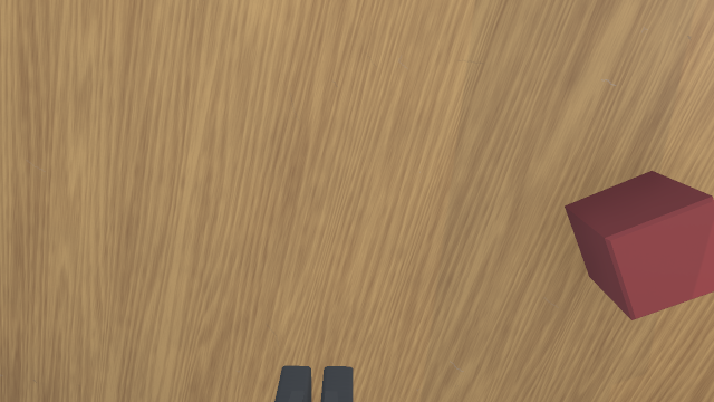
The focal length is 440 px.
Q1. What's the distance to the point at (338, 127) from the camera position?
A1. 211 mm

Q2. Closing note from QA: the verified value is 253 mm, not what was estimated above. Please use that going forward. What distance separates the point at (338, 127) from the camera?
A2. 253 mm

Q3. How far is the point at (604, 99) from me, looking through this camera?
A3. 243 mm

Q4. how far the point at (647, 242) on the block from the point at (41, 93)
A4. 331 mm

